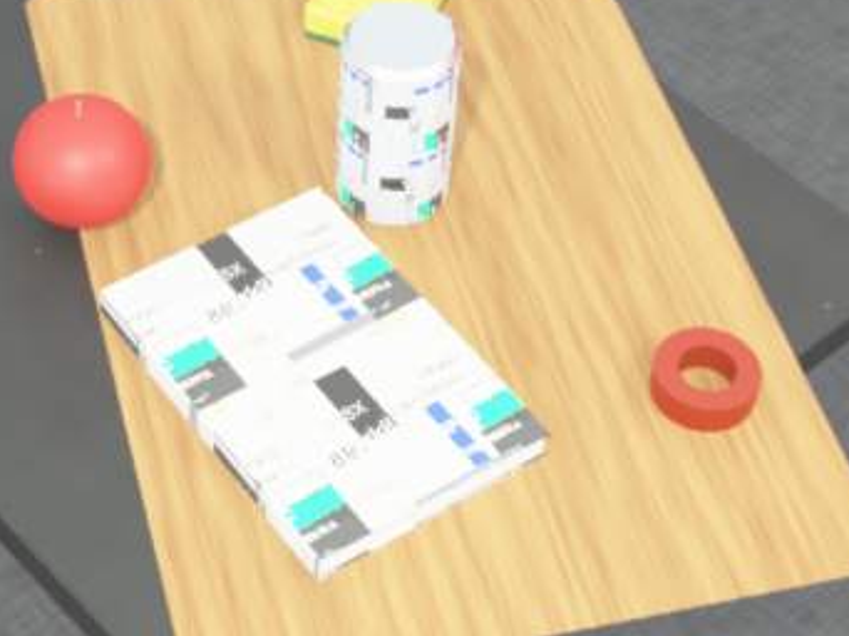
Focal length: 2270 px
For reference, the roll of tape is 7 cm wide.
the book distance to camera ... 154 cm.
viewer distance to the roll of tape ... 153 cm.
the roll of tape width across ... 7 cm.
